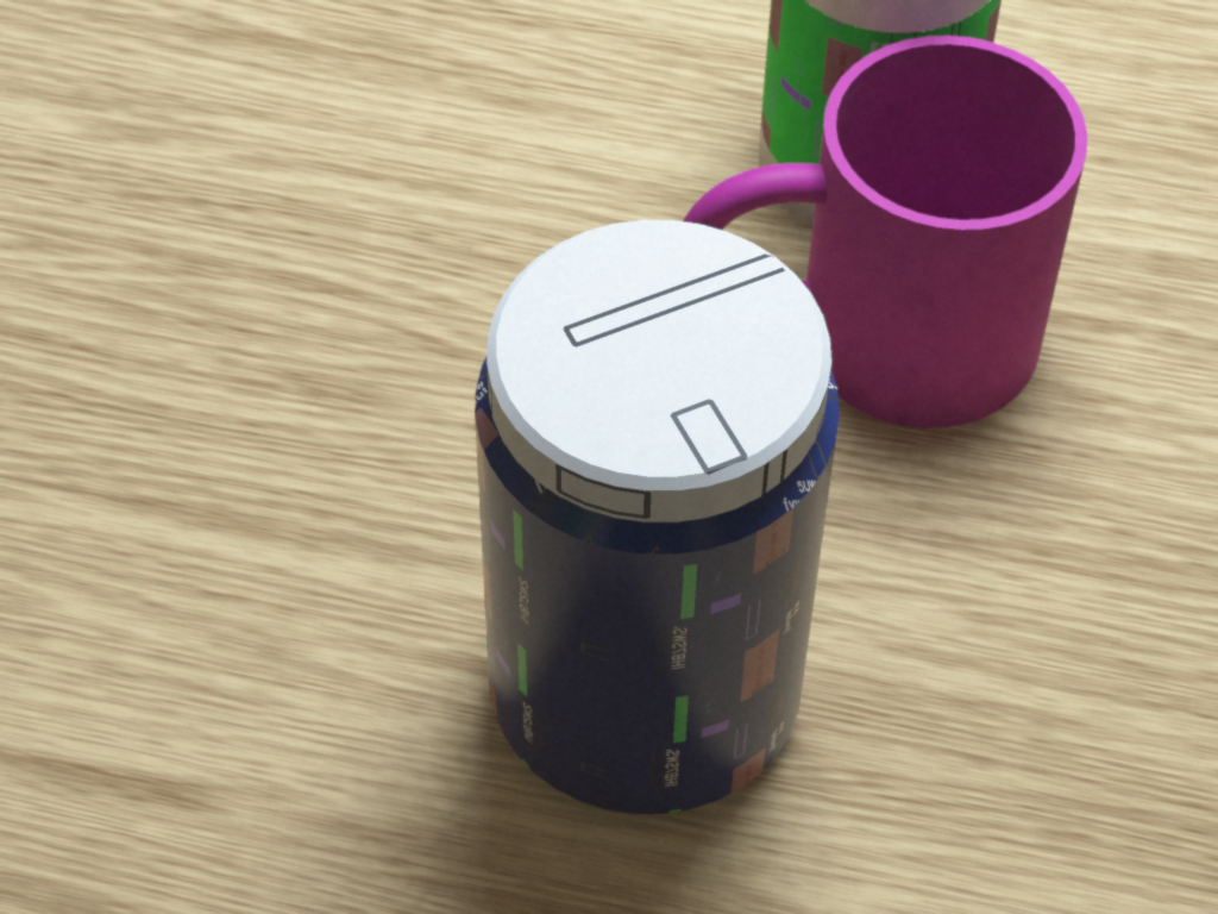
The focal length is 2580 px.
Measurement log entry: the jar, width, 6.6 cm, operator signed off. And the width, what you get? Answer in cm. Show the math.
Physical size ≈ 6.6 cm (your figure)
There's nothing to calculate: the width is 6.6 cm.
